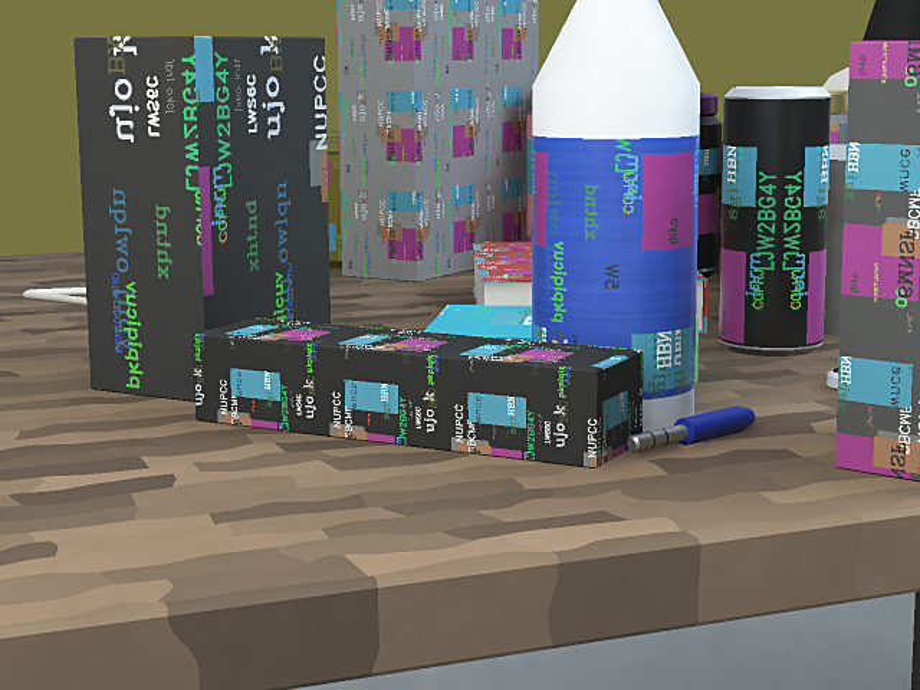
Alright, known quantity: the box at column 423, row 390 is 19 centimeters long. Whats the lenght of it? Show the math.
True size = 19.0 cm (from the question)
No estimate is needed, so the answer is 19.0 cm.
